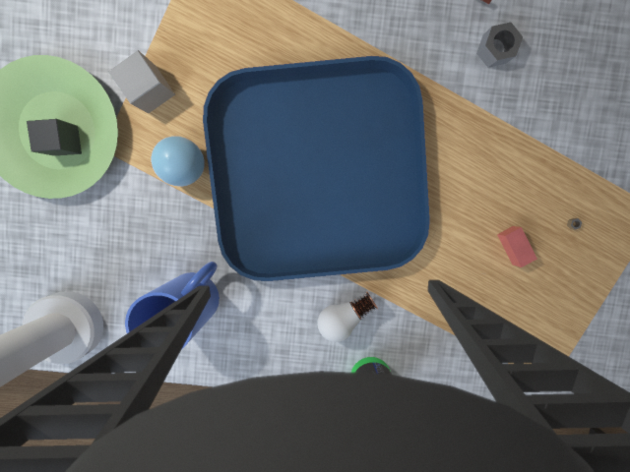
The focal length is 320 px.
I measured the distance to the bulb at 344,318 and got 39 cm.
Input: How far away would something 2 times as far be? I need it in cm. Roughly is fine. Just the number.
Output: 78
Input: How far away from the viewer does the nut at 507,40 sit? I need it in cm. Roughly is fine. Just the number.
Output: 39
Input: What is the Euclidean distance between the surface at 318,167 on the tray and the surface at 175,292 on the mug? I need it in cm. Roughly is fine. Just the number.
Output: 22
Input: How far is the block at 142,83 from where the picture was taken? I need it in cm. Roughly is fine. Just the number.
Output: 36
